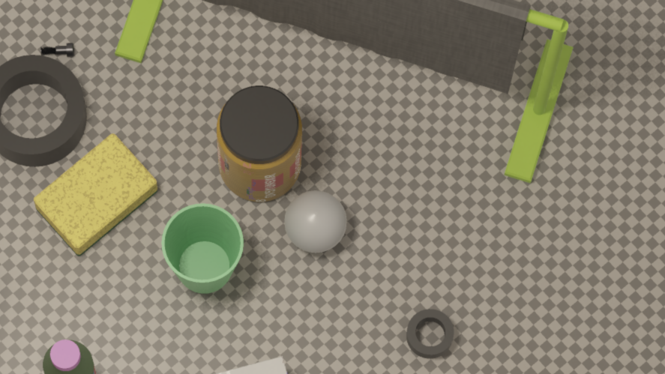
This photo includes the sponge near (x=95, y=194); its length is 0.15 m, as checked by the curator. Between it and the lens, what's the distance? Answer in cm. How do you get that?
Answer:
Real span = 15.0 cm, as given
Edges: (54, 229), (137, 159)
Apparent span = √((137 − 54)² + (229 − 159)²) = 109 px
Focal length ≈ 3220 px
Distance = focal length × real span ÷ apparent span = 3220 × 15.0 ÷ 109 = 443.1 cm
